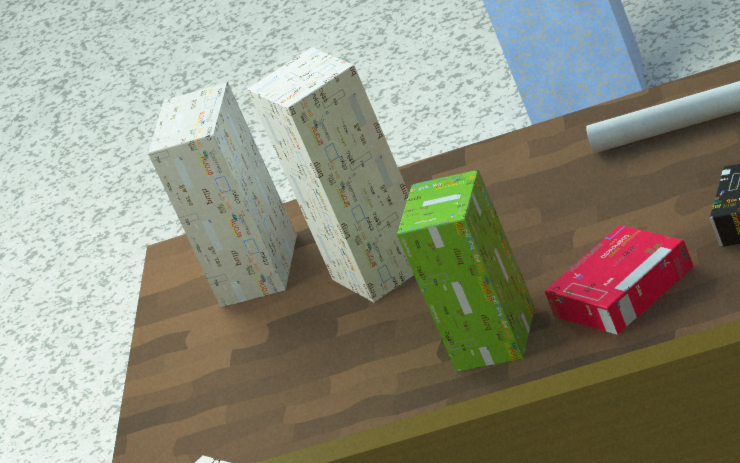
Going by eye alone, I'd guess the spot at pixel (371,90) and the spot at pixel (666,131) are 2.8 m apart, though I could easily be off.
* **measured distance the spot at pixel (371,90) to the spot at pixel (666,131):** 2.4 m.
